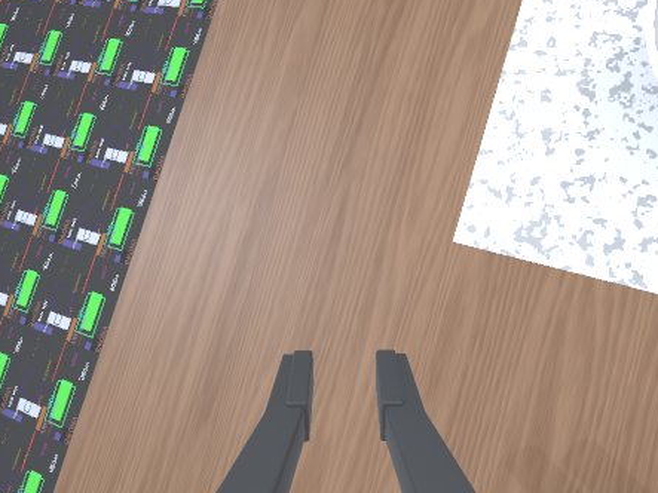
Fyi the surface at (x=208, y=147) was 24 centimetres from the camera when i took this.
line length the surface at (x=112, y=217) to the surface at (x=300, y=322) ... 105.8 centimetres
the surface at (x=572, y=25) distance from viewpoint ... 19.7 centimetres
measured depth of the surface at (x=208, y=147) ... 24 centimetres
